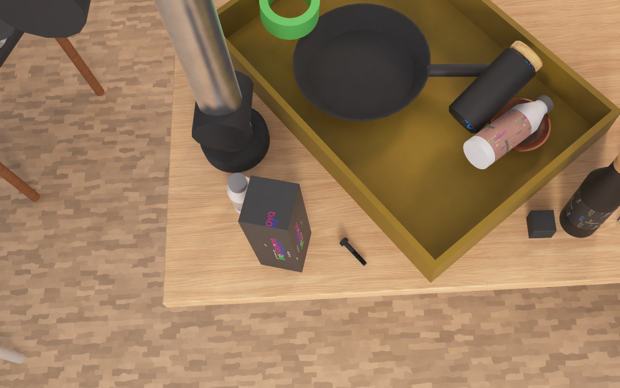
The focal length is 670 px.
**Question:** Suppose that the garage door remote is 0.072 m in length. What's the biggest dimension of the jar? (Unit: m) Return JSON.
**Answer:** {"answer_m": 0.157}

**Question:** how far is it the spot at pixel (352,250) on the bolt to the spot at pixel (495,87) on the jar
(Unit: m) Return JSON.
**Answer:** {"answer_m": 0.343}

